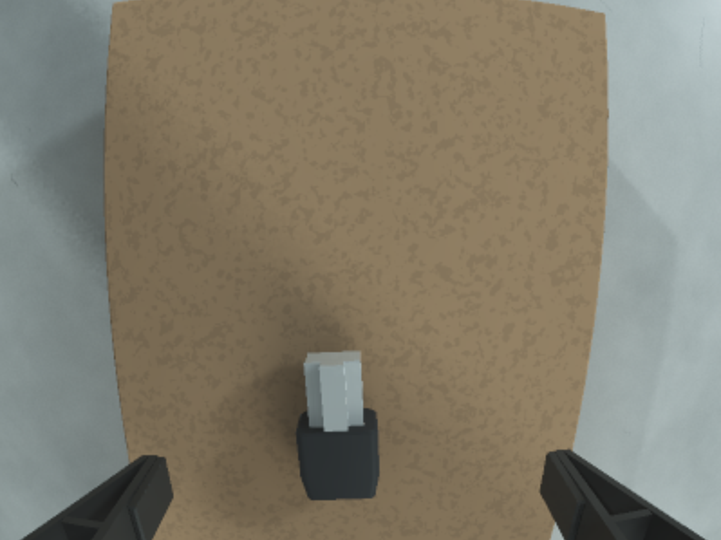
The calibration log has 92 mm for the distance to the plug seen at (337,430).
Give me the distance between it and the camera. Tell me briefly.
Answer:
The distance from the camera to the plug seen at (337,430) is 92 mm.
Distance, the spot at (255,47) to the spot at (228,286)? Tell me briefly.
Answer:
Measured in 3D, the distance from the spot at (255,47) to the spot at (228,286) is 47 mm.
